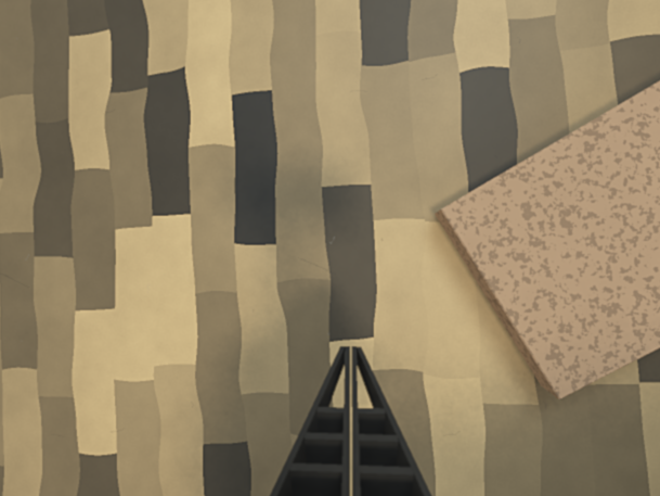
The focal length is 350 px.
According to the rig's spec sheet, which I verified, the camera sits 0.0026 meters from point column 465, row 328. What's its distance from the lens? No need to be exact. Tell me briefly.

I think there's been a mix-up: it looks like 0.23 meters, not 0.0026 meters.

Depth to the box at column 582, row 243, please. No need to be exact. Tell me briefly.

I'd estimate 0.2 meters.

